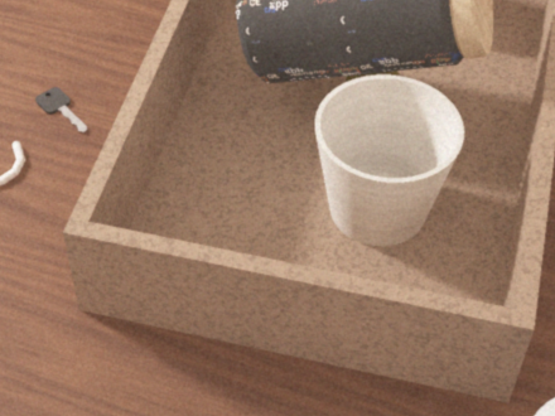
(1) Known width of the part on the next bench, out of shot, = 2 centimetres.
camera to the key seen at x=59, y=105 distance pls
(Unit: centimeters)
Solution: It's about 79 centimetres away.
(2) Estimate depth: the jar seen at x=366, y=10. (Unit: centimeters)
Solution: Close to 69.5 centimetres.
